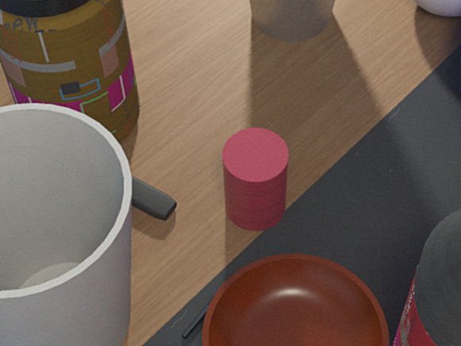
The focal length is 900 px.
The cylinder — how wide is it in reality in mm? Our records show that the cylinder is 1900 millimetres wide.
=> That 1900 millimetres doesn't fit this picture. I'd estimate 31 millimetres.
